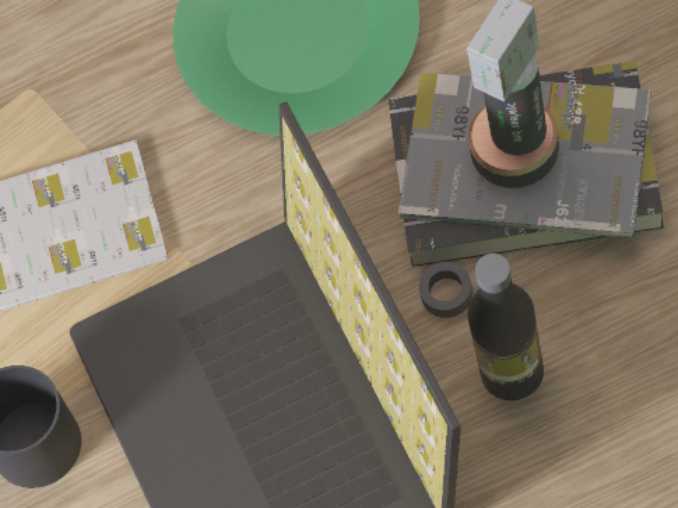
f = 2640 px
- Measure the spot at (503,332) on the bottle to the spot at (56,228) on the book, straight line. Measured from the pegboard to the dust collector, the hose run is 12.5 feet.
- approximately 1.7 feet
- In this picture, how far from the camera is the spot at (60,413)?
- approximately 8 feet
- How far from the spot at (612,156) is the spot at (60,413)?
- approximately 1.9 feet
